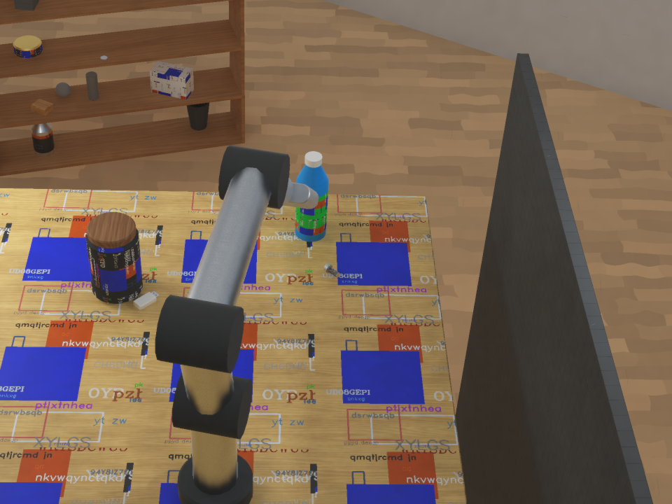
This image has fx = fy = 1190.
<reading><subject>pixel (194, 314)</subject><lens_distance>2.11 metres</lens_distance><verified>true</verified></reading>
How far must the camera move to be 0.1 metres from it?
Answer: 2.01 metres
